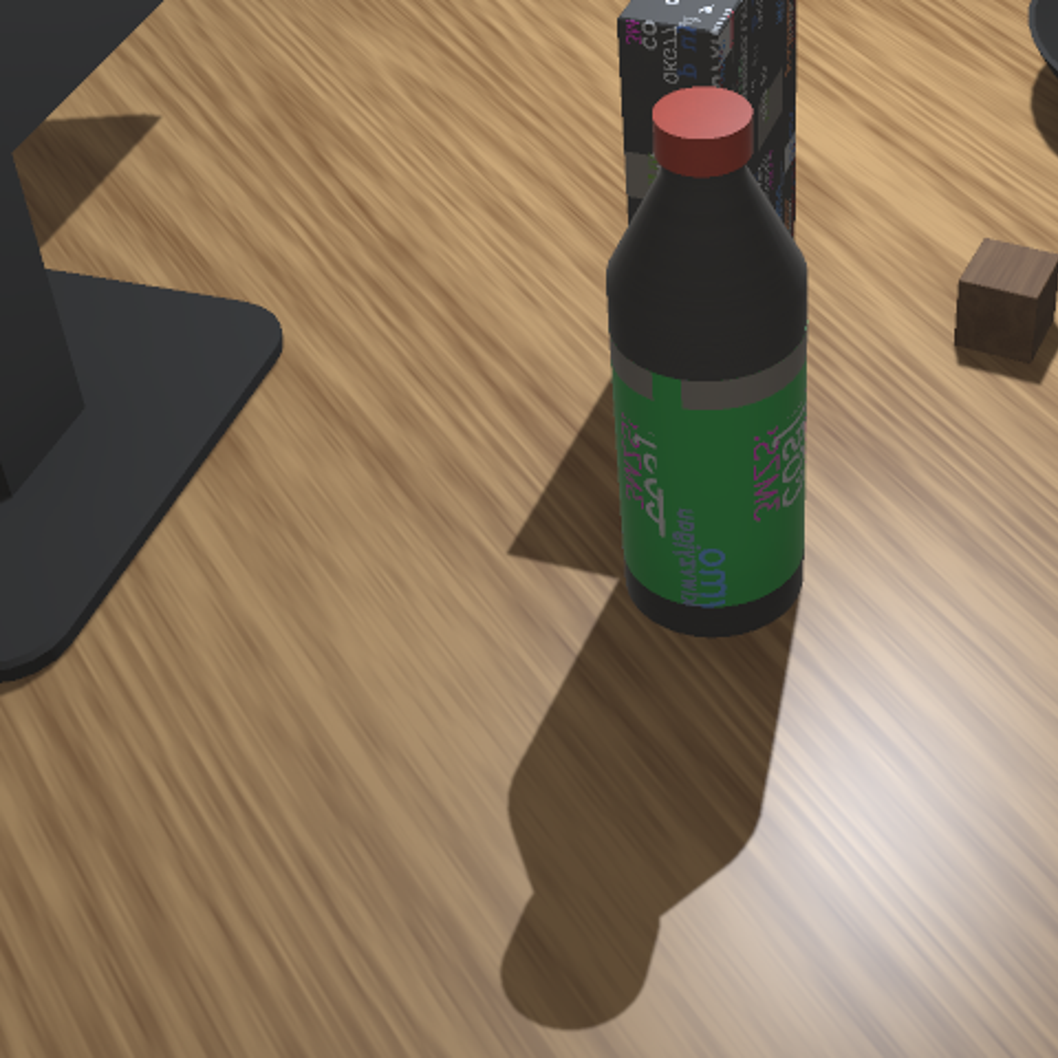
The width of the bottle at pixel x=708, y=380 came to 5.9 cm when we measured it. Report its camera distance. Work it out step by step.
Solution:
True size ≈ 5.9 cm (your figure)
Edges: (611, 361), (805, 361)
Size in pixels = 805 - 611 = 194 px
Focal length ≈ 2060 px
Depth = focal length · true size / size in pixels = 2060 · 5.9 / 194 = 62.6 cm
